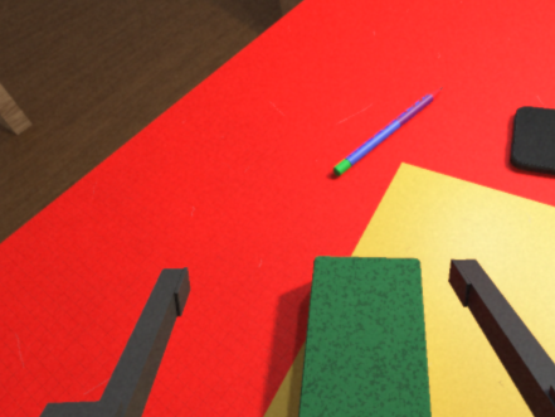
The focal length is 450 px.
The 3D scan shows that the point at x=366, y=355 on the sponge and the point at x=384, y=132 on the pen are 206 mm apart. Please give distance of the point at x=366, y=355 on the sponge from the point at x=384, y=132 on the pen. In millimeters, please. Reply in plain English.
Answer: It comes to 206 mm.
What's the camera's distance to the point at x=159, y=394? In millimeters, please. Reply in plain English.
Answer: It's 300 mm away.
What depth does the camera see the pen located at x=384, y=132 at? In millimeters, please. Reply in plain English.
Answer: The camera is 394 mm from the pen located at x=384, y=132.
